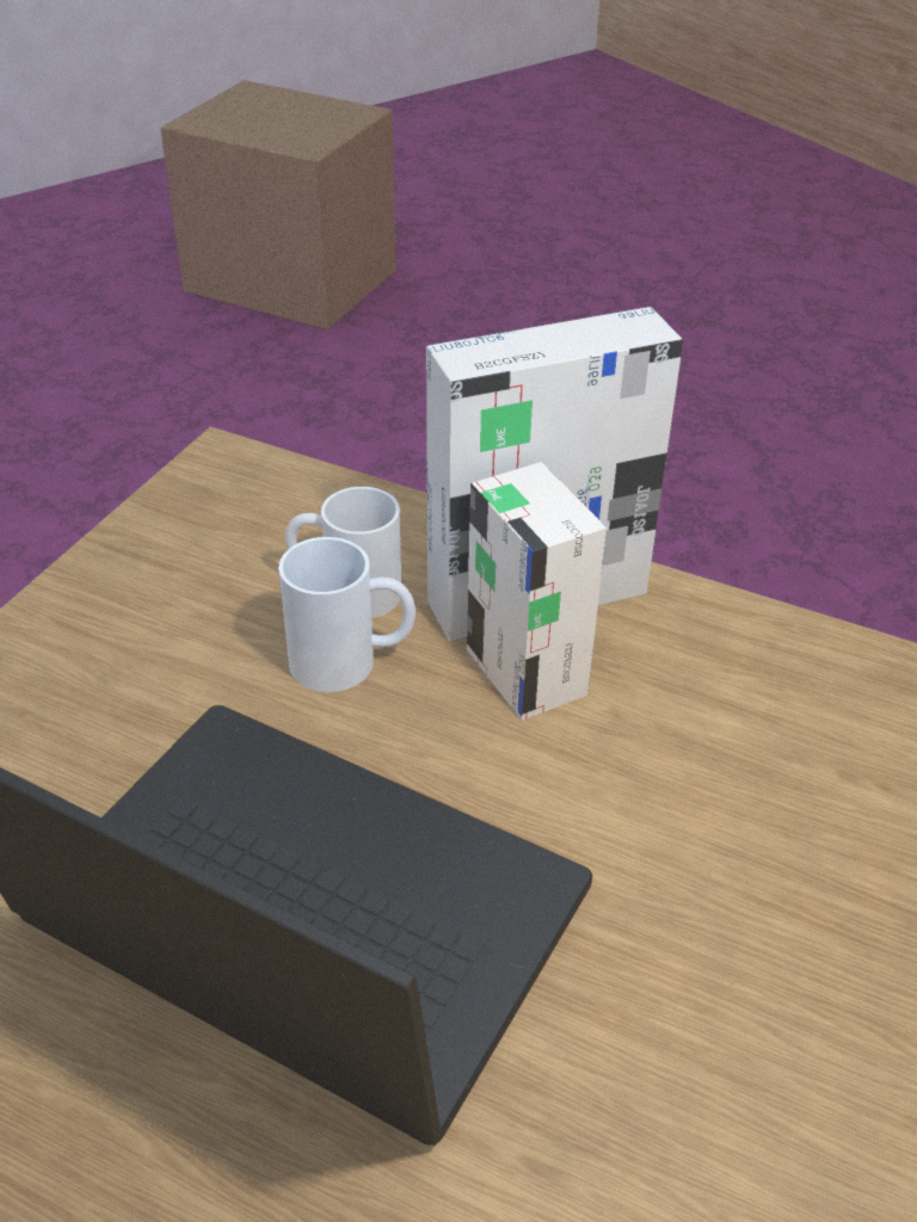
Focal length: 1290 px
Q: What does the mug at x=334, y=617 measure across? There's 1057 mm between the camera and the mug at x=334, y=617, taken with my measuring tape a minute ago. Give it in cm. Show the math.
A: Depth = 105.7 cm (given)
Edges: (284, 619), (413, 605)
Size in pixels = √((413 − 284)² + (619 − 605)²) = 130 px
Real size = depth × size in pixels / focal length = 105.7 × 130 / 1290 = 10.7 cm
